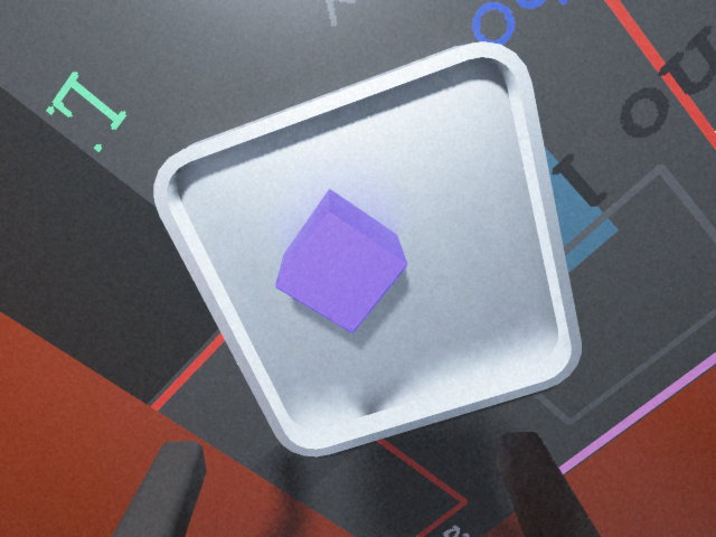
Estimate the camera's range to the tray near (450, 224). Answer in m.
0.21 m
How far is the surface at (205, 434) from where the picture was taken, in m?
0.25 m
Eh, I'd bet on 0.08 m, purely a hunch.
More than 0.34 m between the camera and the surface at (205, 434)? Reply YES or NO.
NO
